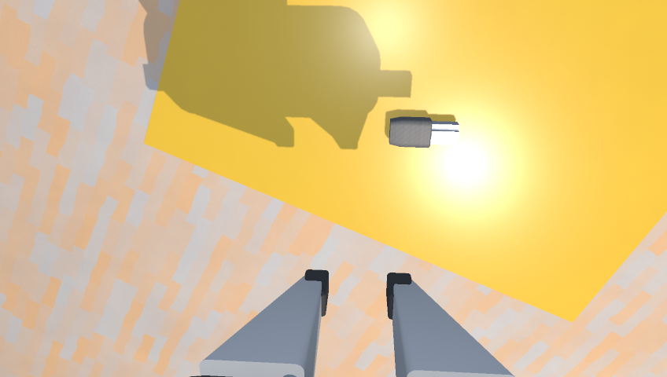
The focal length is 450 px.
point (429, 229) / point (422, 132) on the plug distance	0.07 m
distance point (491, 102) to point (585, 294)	0.15 m
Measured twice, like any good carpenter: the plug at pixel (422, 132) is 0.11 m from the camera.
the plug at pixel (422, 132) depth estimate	0.11 m
